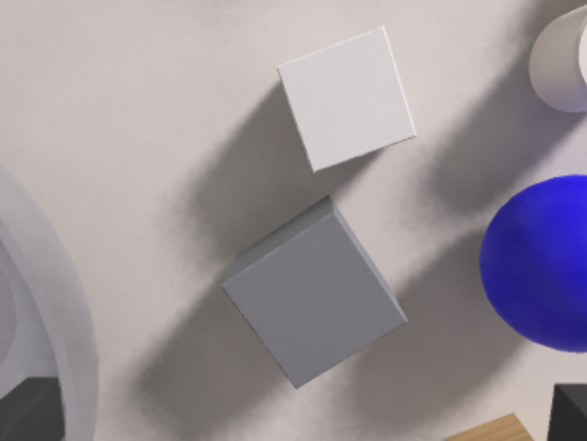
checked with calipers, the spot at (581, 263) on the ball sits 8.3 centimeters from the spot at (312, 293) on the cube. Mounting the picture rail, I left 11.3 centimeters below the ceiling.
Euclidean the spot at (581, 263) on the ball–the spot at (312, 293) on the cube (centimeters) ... 8.3
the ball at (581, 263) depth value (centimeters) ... 15.8
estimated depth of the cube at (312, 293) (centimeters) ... 17.5
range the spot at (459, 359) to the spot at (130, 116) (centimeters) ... 17.2
